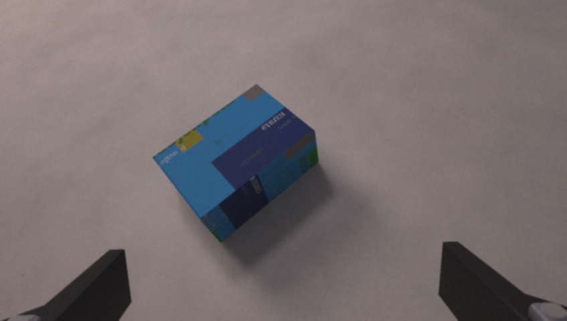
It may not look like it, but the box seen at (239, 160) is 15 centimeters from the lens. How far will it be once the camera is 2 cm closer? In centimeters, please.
13
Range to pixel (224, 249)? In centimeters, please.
15.8
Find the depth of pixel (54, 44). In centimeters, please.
27.3
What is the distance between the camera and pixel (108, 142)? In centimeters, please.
20.6
